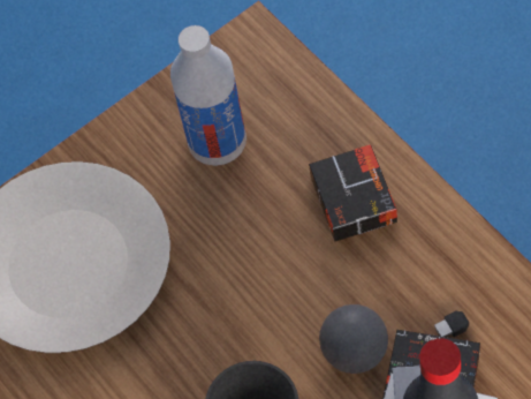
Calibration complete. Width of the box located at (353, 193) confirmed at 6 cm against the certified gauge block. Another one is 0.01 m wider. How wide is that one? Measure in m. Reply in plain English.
That would be 0.07 m.
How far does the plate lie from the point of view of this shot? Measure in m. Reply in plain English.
The distance from the camera to the plate is 1.48 m.
